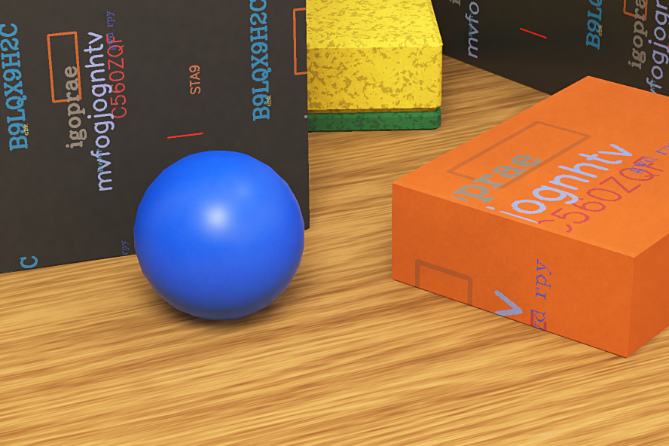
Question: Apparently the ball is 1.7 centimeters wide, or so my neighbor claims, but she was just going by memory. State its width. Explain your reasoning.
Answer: Distance ≈ 48.9 cm
Opposite edges: (134, 235), (303, 235)
Size in the image = 303 − 134 = 169 px
Focal length ≈ 1970 px
Real size = distance × size in the image / focal length = 48.9 × 169 / 1970 = 4.2 cm
